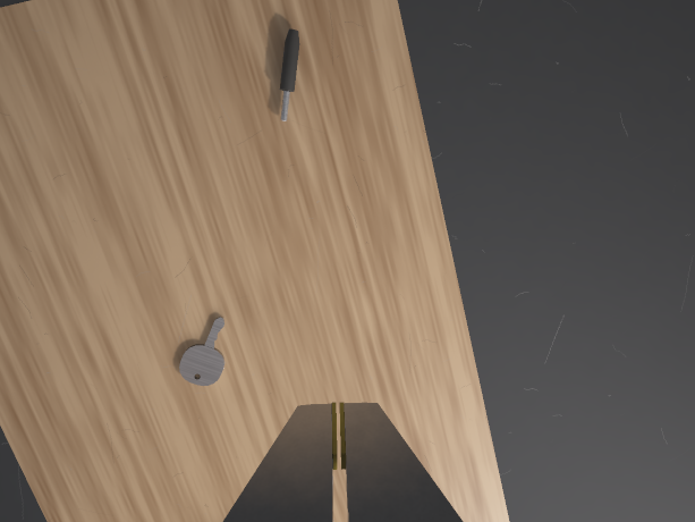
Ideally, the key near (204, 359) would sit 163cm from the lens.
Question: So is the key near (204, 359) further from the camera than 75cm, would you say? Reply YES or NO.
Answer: NO

